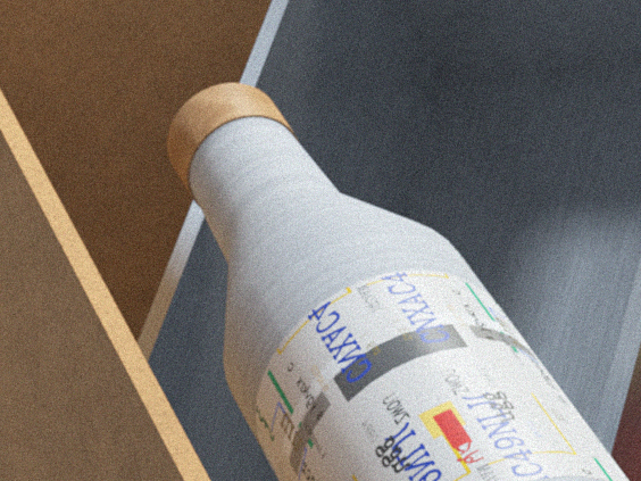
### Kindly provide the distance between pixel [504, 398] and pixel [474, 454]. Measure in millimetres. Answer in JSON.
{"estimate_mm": 19}

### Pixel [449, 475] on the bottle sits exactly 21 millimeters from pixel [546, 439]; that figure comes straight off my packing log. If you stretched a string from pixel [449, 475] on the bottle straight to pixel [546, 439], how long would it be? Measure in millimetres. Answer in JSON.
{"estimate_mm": 21}

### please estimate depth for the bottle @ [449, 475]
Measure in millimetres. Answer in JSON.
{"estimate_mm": 472}

